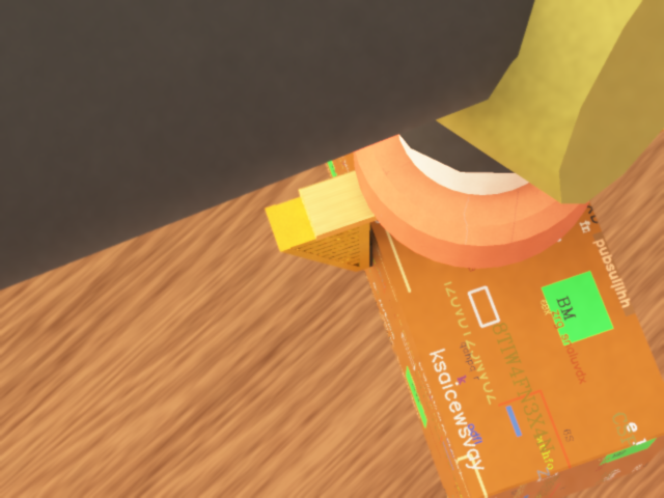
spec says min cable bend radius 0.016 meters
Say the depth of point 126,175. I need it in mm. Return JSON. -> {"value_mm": 274}
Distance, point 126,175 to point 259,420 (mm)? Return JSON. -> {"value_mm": 1496}
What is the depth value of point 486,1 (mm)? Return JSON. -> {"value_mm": 340}
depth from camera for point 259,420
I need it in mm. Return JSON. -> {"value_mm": 1759}
